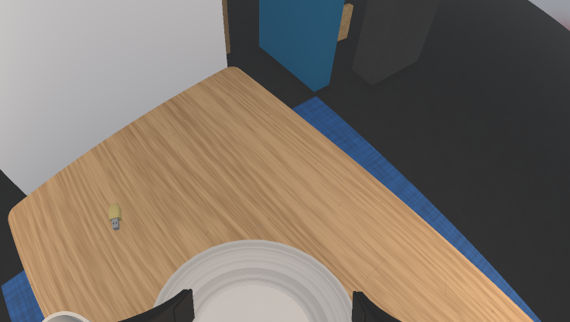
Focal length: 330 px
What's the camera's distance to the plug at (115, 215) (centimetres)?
34.6 cm

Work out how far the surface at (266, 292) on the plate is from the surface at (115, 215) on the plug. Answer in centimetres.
19.4 cm

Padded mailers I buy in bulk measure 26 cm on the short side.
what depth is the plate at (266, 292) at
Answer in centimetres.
31.5 cm

